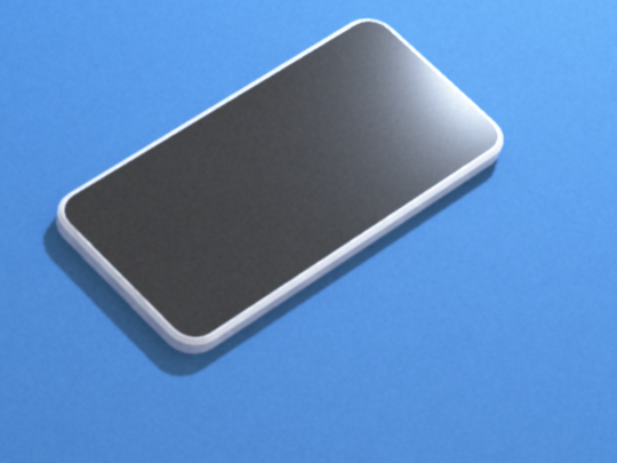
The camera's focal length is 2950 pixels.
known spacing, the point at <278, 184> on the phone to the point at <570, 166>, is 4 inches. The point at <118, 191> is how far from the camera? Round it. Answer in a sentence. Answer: The camera is separated from the point at <118, 191> by 36 inches.
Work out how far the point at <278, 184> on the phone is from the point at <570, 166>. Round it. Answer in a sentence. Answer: A straight line from the point at <278, 184> on the phone to the point at <570, 166> would be 4 inches long.
